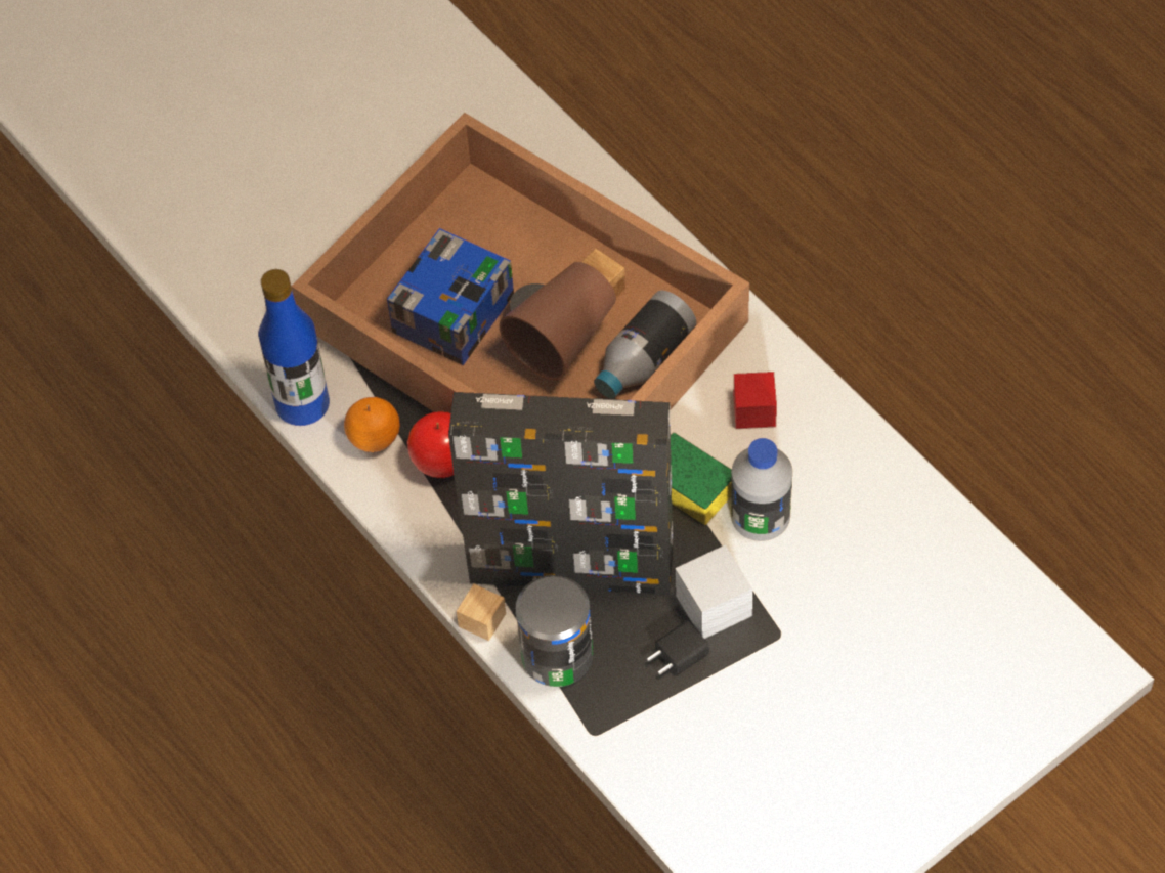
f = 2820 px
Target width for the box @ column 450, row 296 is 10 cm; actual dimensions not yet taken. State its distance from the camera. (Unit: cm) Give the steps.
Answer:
Physical span ≈ 10.9 cm
Edges: (410, 267), (491, 325)
Span in the image = sqrt((491 - 410)^2 + (325 - 267)^2) = 100 px
Distance = focal length * physical span / span in the image = 2820 * 10.9 / 100 = 307.4 cm
